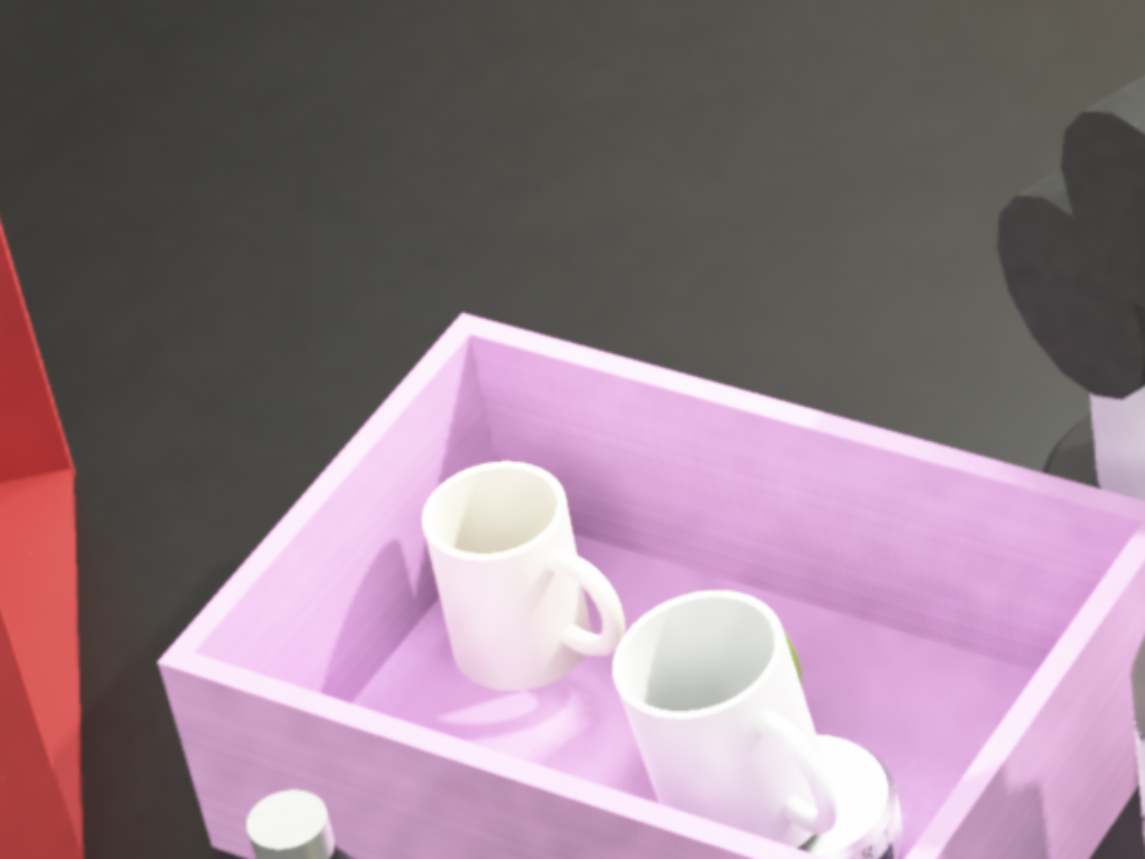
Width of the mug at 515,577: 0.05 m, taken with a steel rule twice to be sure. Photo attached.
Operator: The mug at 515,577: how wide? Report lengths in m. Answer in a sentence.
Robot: It's 0.05 m.
